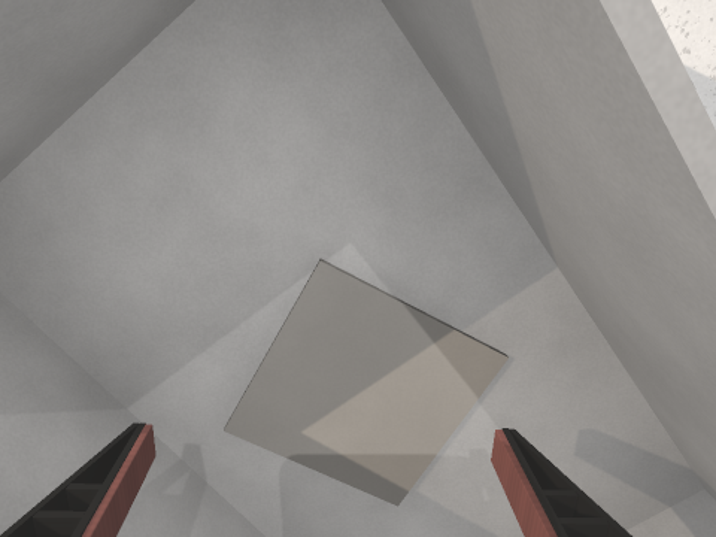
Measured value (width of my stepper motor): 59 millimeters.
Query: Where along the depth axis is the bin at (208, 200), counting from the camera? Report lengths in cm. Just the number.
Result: 12.9
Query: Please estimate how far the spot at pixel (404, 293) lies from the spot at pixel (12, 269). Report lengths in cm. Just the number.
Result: 10.8
